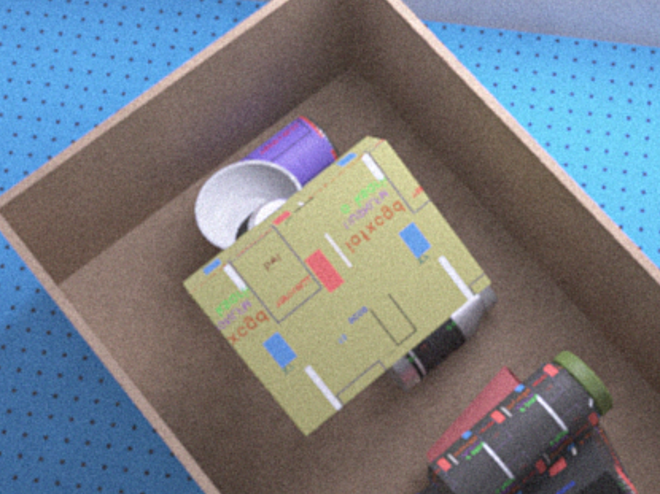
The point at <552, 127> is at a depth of 138 cm.
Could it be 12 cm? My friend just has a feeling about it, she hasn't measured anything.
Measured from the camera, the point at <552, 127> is 138 cm away.
